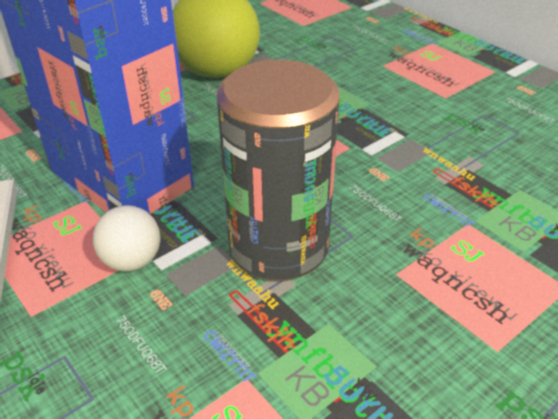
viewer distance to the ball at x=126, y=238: 36.7 cm
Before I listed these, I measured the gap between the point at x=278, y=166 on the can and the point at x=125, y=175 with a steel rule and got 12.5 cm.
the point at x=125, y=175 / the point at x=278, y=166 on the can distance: 12.5 cm
